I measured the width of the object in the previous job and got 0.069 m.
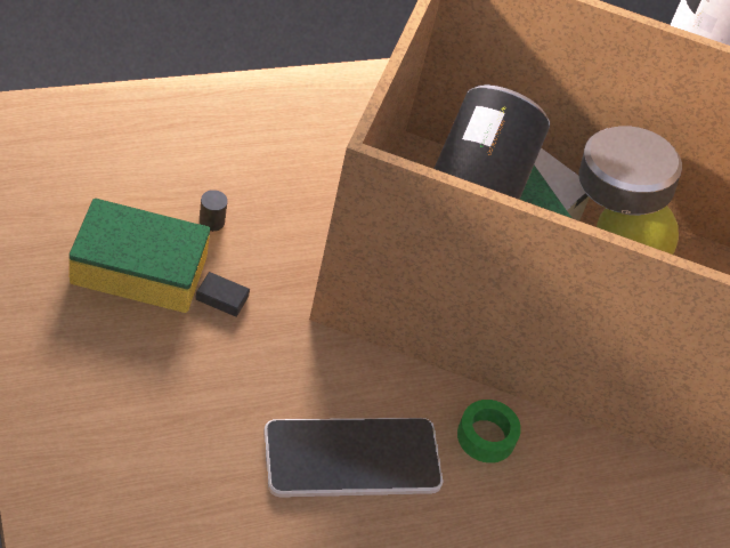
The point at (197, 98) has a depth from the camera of 1.347 m.
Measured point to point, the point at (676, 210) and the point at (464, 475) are 0.361 m apart.
